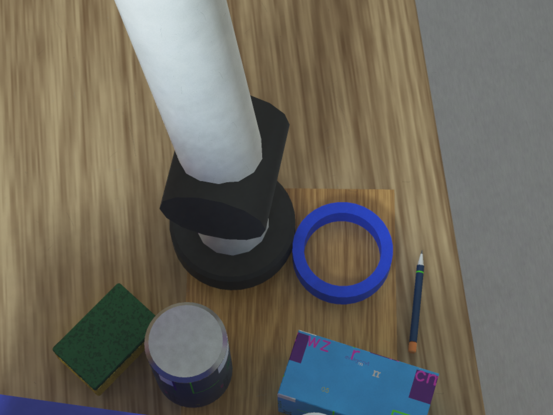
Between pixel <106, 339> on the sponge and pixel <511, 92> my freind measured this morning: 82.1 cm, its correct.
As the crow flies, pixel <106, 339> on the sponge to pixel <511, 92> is 82.1 cm.
